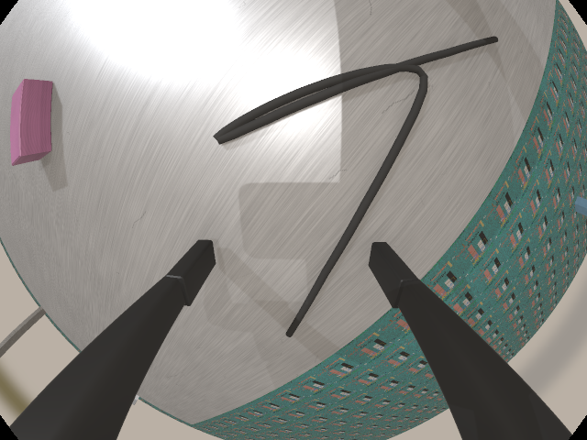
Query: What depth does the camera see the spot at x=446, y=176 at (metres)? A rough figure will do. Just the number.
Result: 0.1
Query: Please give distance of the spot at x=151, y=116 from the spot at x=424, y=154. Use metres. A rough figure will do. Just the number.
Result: 0.15
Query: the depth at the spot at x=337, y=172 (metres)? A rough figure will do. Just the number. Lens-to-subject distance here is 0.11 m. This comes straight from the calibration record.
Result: 0.11
